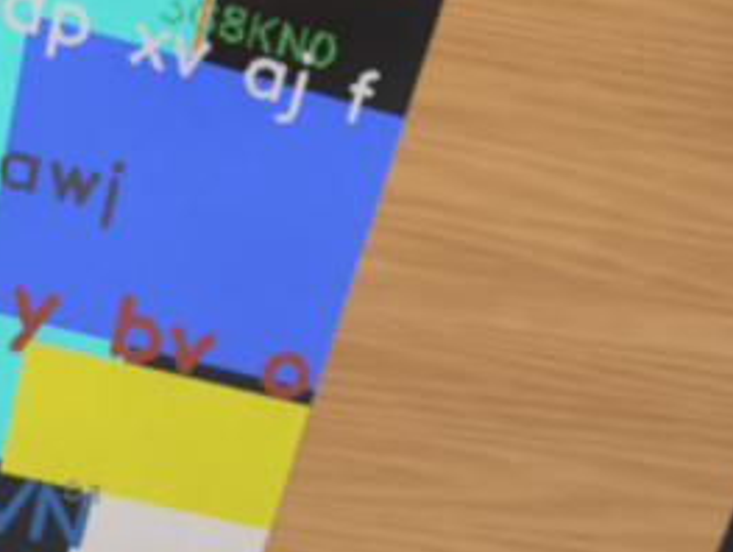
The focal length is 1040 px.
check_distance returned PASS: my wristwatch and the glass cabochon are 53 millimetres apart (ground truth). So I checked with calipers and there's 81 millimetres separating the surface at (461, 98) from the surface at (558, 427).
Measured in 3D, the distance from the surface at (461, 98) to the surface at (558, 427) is 81 millimetres.
